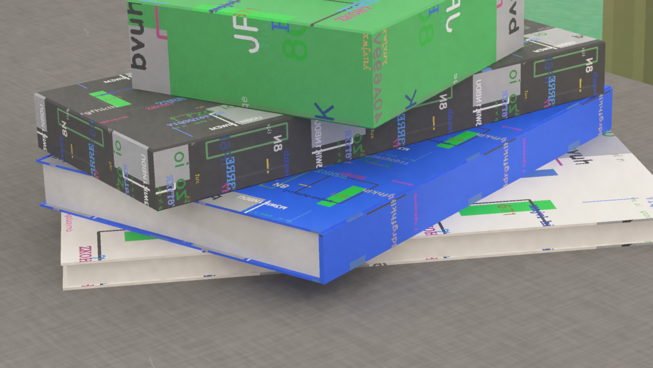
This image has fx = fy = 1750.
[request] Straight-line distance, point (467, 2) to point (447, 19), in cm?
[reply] 1.6 cm
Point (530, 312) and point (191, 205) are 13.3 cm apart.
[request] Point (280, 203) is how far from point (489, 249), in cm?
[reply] 8.6 cm
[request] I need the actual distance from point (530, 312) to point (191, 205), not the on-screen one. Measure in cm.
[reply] 13.3 cm
